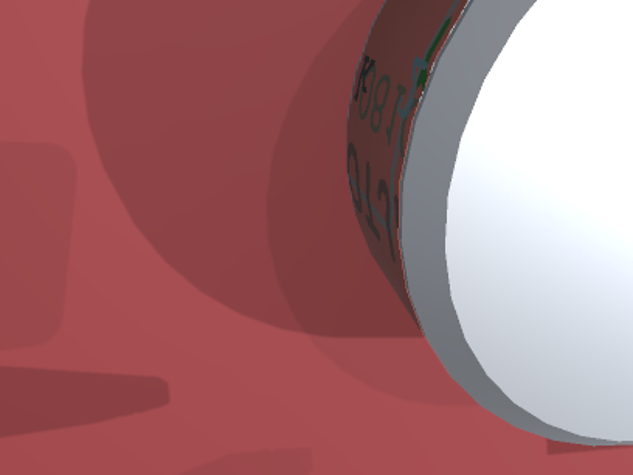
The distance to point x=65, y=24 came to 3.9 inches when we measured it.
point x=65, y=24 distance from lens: 3.9 inches
